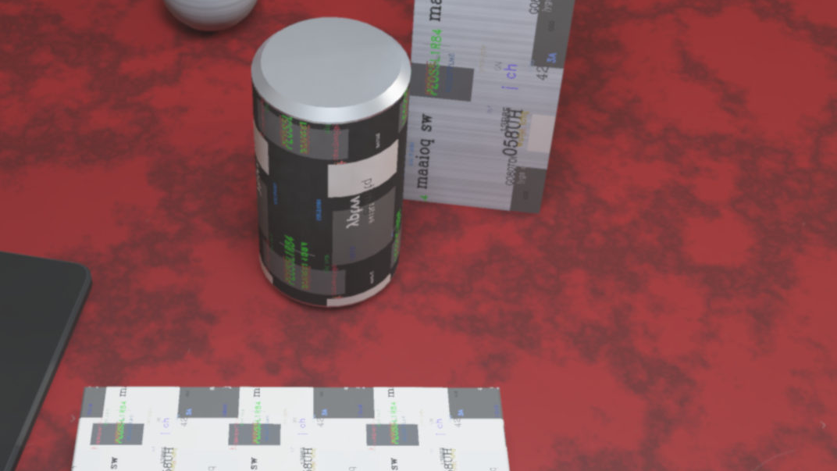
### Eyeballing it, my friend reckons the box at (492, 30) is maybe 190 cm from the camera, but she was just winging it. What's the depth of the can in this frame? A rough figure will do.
55 cm

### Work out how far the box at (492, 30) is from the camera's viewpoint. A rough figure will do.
59 cm

